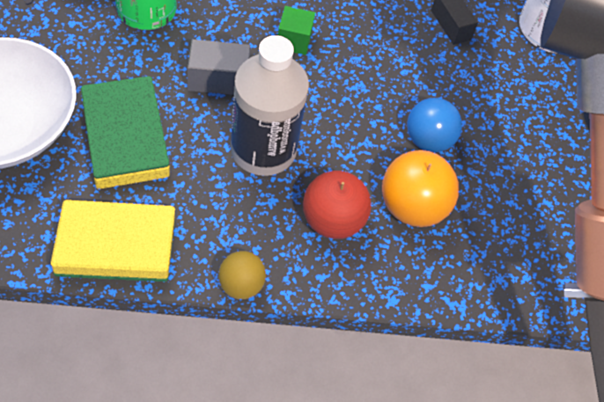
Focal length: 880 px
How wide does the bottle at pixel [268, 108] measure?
66 millimetres
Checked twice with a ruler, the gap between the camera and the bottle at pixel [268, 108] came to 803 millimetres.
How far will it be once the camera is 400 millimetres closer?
403 millimetres
